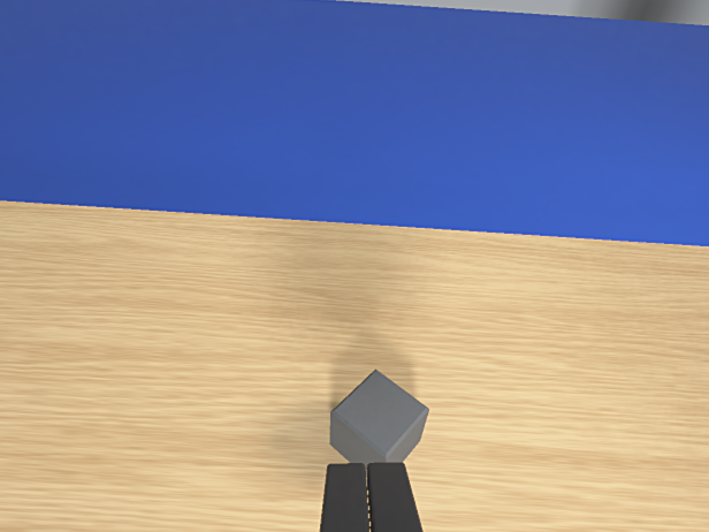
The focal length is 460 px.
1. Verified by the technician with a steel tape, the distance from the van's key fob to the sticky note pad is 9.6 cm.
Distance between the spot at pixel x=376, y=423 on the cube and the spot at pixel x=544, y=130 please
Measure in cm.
232.7 cm
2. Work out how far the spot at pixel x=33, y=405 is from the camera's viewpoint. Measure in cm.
25.4 cm
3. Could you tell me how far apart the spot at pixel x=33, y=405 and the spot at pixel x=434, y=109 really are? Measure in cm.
234.5 cm
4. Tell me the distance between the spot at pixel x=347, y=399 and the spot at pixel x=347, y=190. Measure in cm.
154.1 cm
